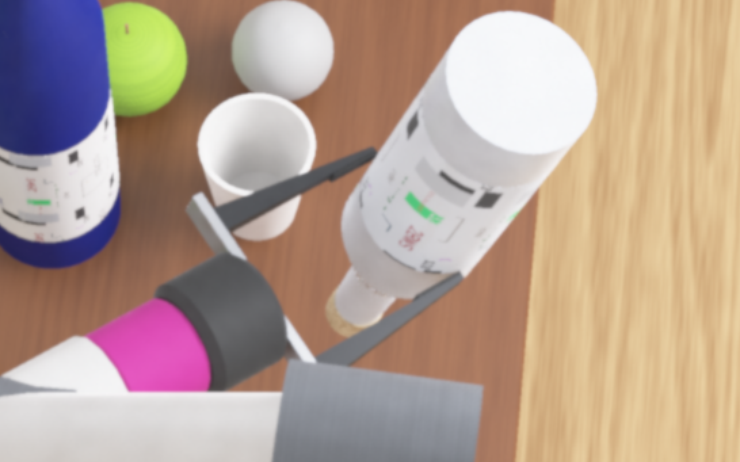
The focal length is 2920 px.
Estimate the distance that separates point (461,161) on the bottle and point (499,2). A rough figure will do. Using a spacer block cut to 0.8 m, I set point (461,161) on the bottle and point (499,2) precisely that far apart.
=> 0.8 m.
